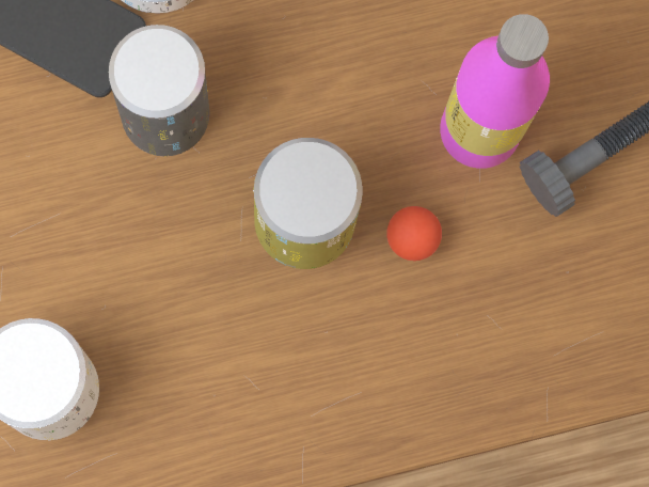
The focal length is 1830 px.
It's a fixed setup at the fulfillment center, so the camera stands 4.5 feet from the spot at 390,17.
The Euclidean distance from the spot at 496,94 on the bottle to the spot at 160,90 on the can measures 0.7 feet.
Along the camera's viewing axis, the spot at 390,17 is 4.5 feet out.
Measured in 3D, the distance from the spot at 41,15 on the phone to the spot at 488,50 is 1.2 feet.
